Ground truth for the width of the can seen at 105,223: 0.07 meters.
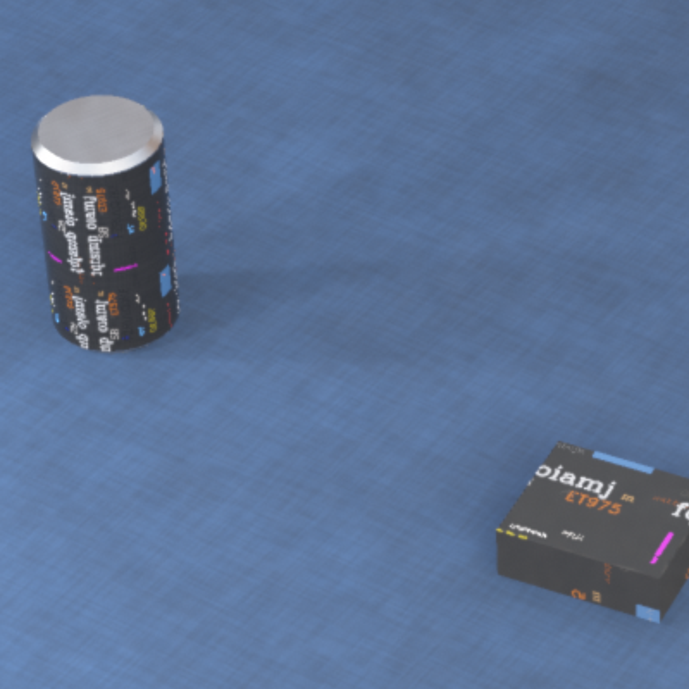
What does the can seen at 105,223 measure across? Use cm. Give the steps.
Actual size: about 7.0 cm (given)
Answer: 7.0 cm
